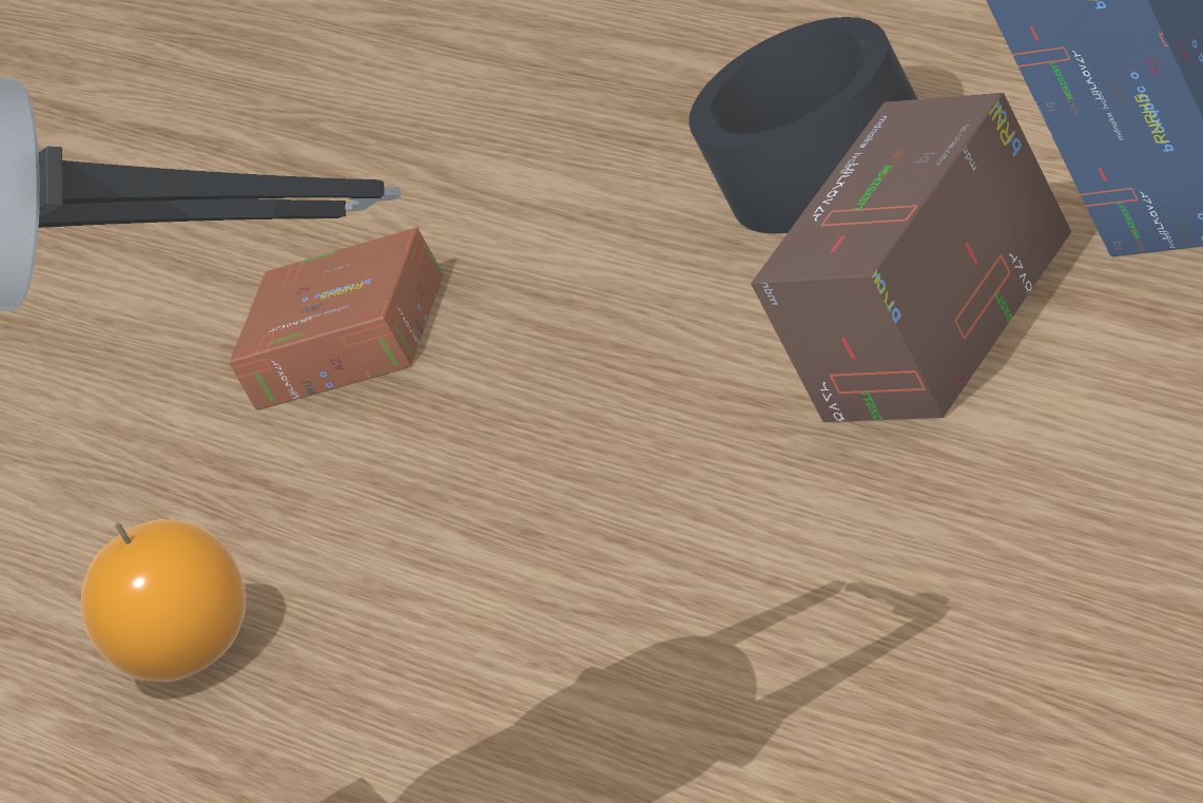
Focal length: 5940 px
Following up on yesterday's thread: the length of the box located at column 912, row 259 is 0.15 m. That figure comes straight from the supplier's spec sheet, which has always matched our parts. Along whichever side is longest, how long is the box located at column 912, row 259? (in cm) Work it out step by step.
Real size ≈ 15.0 cm (your figure)
There's nothing to calculate: the length is 15.0 cm.
